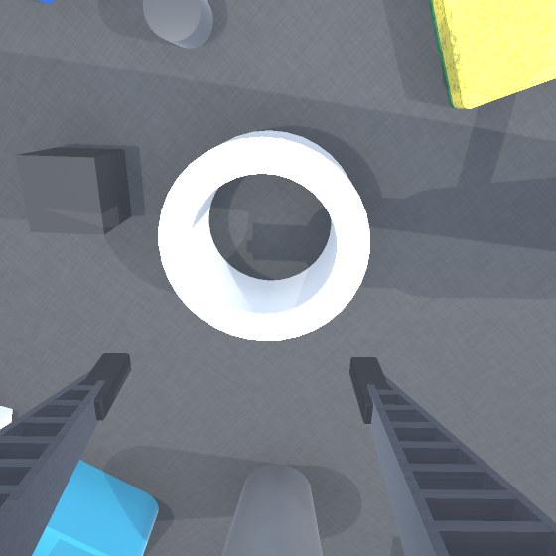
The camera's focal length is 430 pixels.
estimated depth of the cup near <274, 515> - 29.3 cm.
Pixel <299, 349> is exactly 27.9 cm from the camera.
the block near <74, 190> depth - 20.9 cm.
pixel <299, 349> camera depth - 27.9 cm.
